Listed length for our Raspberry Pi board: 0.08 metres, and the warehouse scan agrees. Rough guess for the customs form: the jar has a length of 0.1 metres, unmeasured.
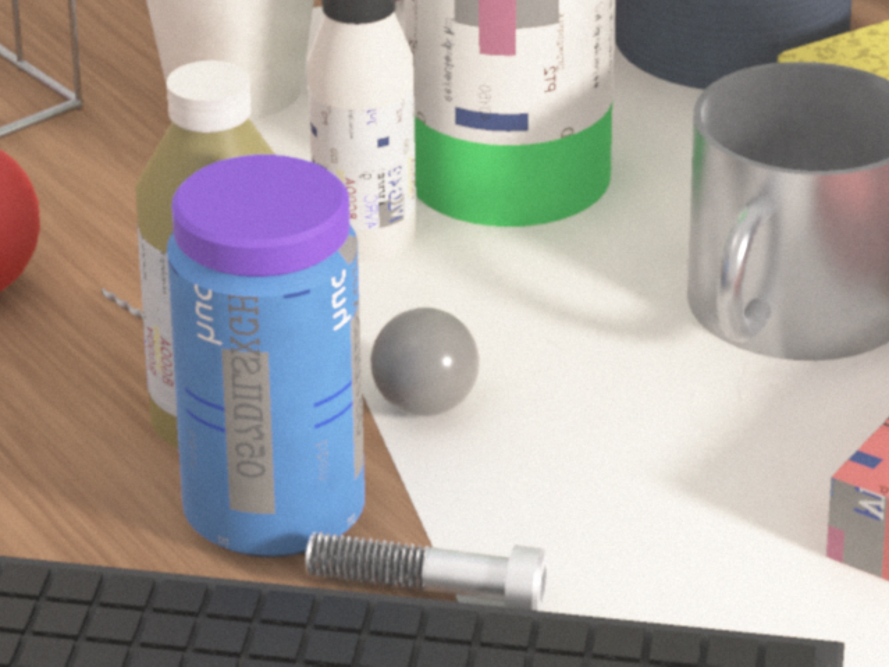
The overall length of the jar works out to 0.14 metres.
